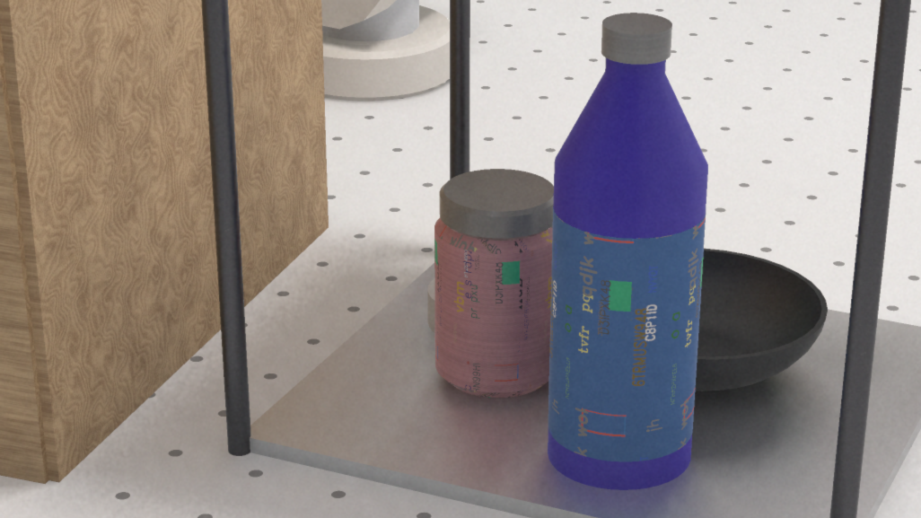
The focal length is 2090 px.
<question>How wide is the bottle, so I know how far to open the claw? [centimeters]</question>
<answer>6.7 centimeters.</answer>
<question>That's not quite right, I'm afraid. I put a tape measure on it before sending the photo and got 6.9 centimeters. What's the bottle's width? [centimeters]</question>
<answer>6.9 centimeters.</answer>
